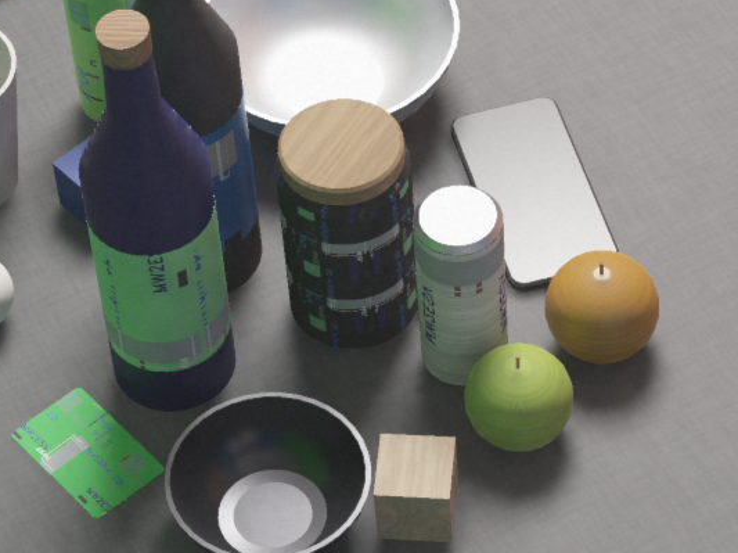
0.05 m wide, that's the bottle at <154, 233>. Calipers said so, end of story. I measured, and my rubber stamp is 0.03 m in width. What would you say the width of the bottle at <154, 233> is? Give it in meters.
0.05 m
